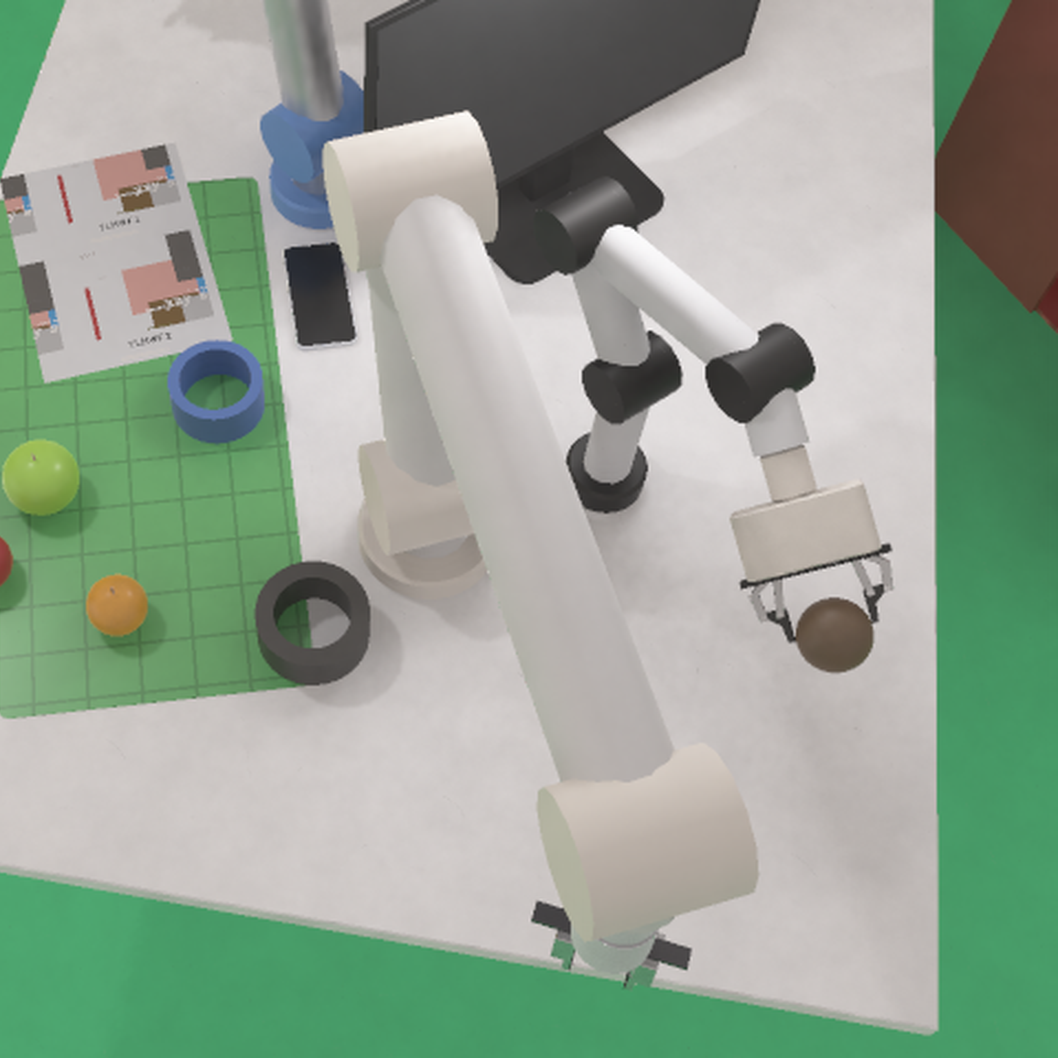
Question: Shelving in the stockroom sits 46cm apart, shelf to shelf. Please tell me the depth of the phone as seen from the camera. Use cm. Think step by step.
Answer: True size ≈ 6.9 cm
Endpoints: (289, 301), (350, 291)
Size in the image = √((350 − 289)² + (301 − 291)²) = 62 px
Focal length ≈ 1550 px
Depth = focal length × true size / size in the image = 1550 × 6.9 / 62 = 172.5 cm
